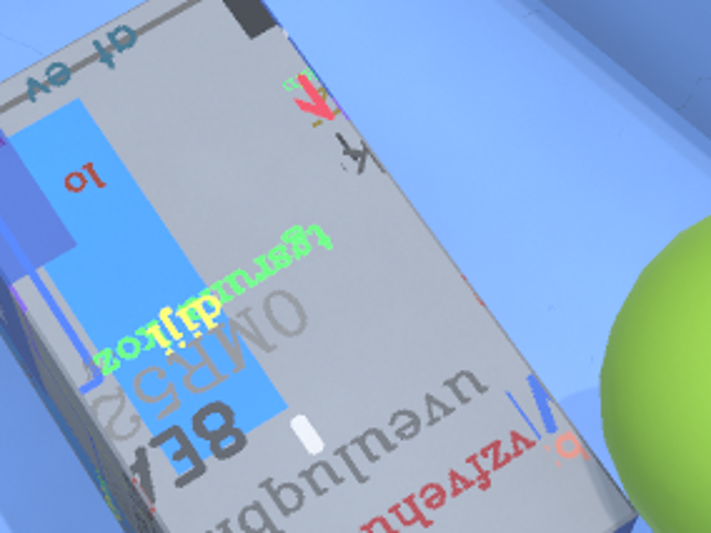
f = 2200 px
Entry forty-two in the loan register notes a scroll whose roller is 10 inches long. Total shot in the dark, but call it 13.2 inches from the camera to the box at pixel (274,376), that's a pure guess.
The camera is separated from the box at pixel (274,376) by 14.9 inches.
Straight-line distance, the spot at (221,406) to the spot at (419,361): 1.4 inches.
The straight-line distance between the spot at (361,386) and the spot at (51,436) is 4.2 inches.
